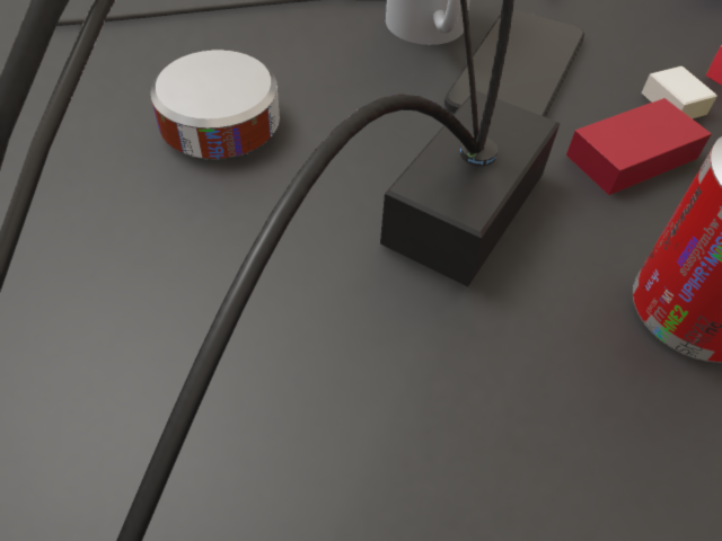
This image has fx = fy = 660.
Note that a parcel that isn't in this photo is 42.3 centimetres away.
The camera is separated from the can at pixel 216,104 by 43 centimetres.
